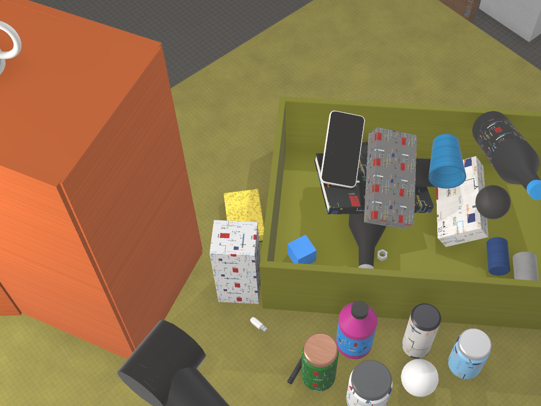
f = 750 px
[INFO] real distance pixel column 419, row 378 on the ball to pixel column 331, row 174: 1.4 feet
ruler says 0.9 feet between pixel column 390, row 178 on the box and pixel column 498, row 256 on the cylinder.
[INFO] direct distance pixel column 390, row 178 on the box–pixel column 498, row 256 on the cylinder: 0.9 feet
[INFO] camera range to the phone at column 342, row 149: 4.8 feet
